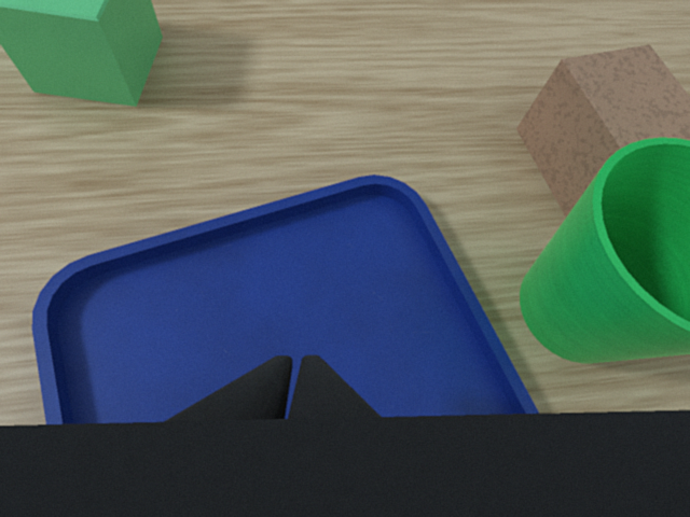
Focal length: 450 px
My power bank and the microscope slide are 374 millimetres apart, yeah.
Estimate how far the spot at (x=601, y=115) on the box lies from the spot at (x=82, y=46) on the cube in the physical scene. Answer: roughly 244 millimetres
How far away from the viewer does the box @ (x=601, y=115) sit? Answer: roughly 208 millimetres
